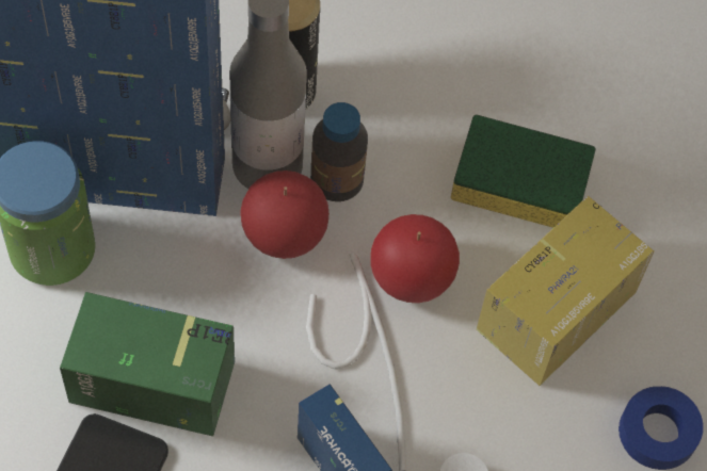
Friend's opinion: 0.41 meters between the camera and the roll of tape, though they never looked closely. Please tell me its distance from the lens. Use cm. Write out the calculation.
Physical span ≈ 6.3 cm
Opposite edges: (624, 409), (697, 446)
Span in the image = √((697 - 624)² + (446 - 409)²) = 82 px
Focal length ≈ 1690 px
Distance from the camera = focal length × physical span / span in the image = 1690 × 6.3 / 82 = 129.8 cm
